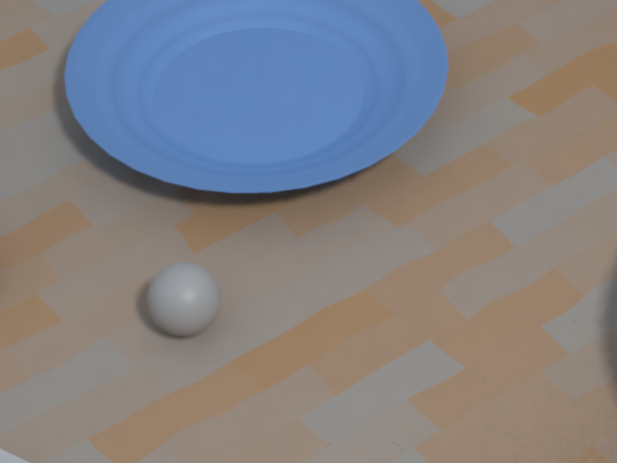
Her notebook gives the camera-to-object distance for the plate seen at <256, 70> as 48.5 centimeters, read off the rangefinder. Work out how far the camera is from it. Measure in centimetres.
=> The camera is 48.5 cm from the plate seen at <256, 70>.
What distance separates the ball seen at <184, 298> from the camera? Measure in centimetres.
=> It's 40.5 cm away.
